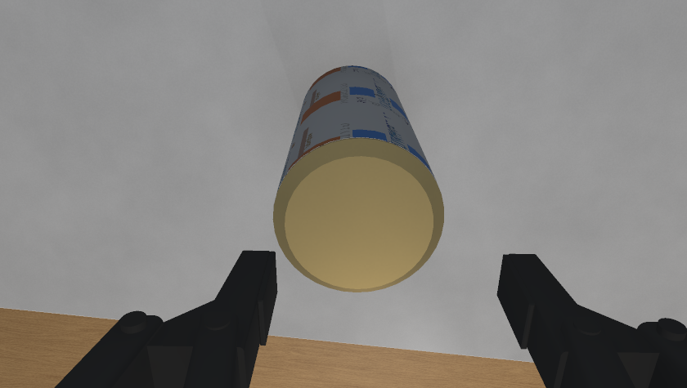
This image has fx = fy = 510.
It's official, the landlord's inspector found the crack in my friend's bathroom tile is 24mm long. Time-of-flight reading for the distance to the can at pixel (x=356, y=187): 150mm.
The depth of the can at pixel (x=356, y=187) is 150mm.
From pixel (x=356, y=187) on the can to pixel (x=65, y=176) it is 216mm.
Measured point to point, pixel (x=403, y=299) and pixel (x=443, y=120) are 118mm apart.
